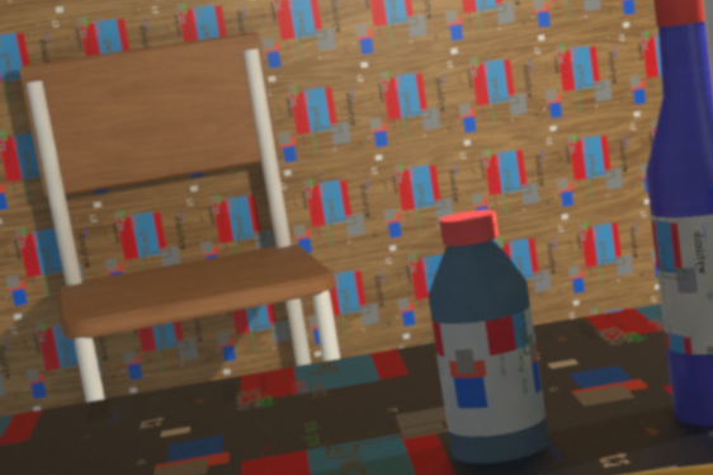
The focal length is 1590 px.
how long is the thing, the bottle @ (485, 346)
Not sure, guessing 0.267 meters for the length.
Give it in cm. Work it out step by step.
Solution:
Distance ≈ 84.9 cm
Edge pixels: (466, 212), (502, 459)
Span in the image = √((502 − 466)² + (459 − 212)²) = 250 px
Real span = distance × span in the image / focal length = 84.9 × 250 / 1590 = 13.3 cm
